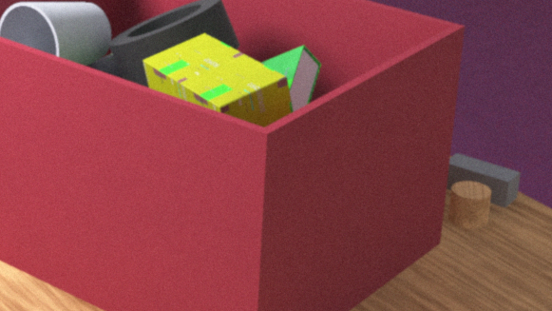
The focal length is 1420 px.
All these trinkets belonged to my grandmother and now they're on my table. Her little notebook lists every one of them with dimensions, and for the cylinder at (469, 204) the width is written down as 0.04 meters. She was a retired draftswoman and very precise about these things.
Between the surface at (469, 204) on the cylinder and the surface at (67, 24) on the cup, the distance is 0.48 meters.
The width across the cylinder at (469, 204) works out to 0.04 meters.
